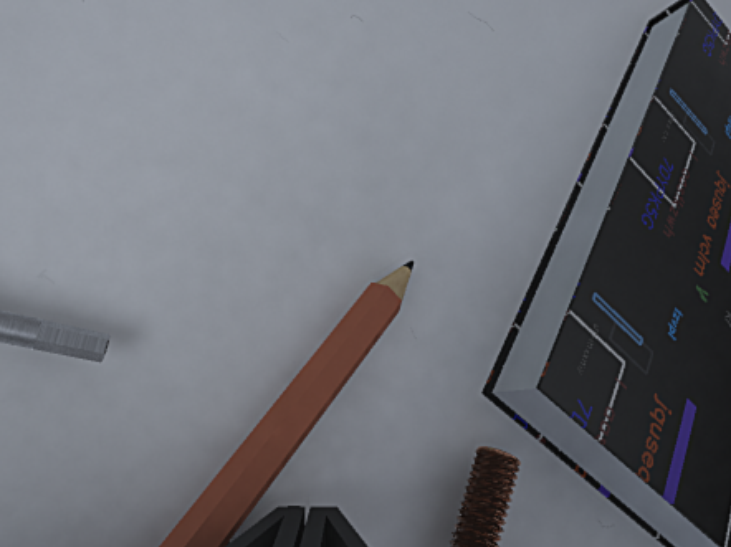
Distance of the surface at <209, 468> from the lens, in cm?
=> around 10.3 cm
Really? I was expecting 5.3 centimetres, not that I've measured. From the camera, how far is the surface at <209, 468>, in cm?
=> around 10.3 cm
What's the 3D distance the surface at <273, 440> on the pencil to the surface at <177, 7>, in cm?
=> around 9.1 cm
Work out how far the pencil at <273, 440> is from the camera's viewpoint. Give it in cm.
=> around 10.2 cm
